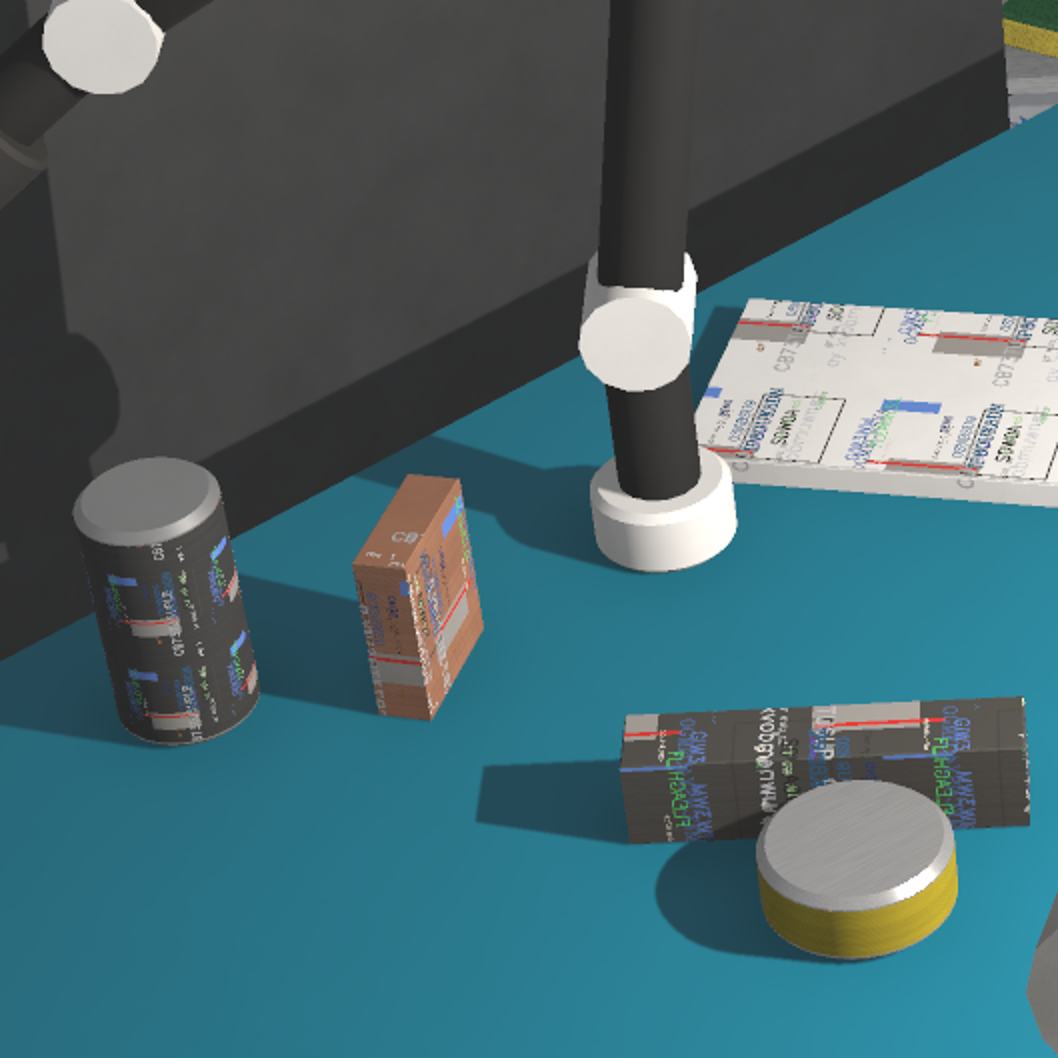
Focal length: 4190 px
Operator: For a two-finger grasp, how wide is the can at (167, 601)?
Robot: 0.07 m.
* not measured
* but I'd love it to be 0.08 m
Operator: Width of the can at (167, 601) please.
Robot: 0.07 m.
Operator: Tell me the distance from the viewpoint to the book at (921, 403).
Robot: 2.09 m.
